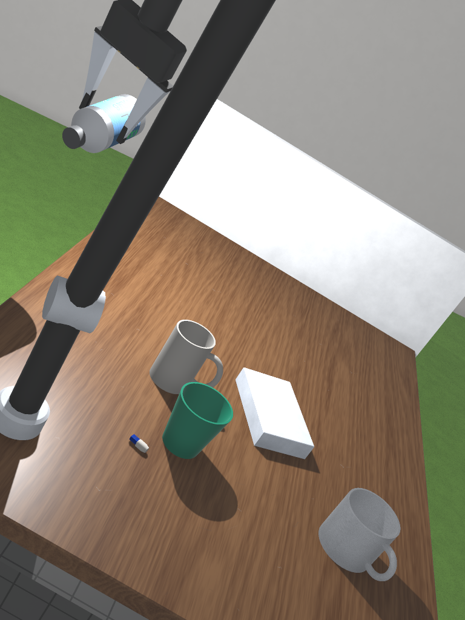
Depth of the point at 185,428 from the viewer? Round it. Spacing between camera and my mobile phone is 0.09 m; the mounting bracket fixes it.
0.99 m

